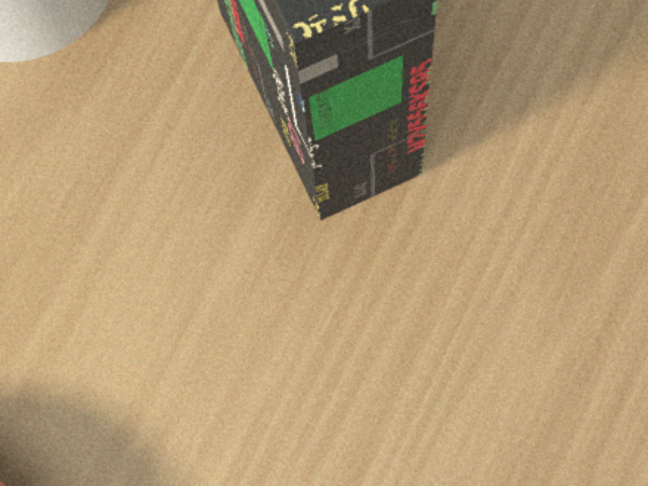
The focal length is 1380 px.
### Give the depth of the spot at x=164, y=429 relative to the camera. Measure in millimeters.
496 mm

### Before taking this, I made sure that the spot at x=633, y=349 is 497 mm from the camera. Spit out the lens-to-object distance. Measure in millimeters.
497 mm

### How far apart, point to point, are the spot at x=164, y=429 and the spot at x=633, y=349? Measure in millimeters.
173 mm

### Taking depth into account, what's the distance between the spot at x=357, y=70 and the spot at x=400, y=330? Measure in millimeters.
135 mm

